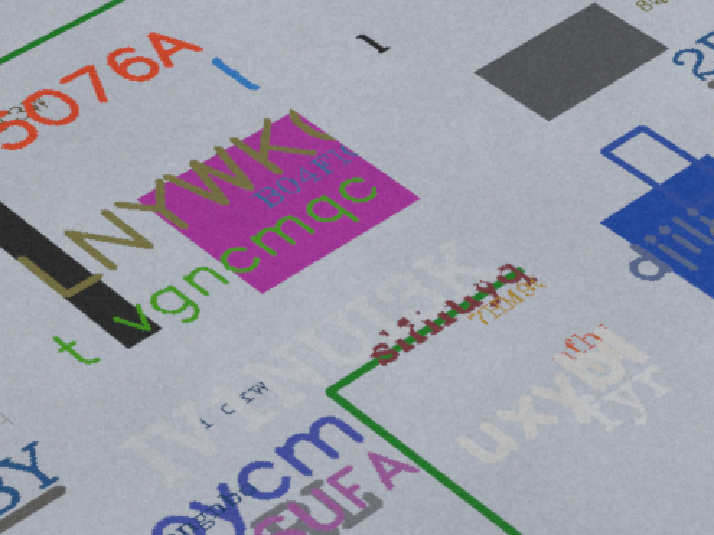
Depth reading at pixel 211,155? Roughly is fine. 0.27 metres
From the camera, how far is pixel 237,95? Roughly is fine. 0.28 metres
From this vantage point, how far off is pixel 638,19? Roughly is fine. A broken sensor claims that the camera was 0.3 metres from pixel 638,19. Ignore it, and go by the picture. 0.28 metres
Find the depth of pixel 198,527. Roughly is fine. 0.23 metres
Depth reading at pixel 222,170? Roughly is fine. 0.27 metres
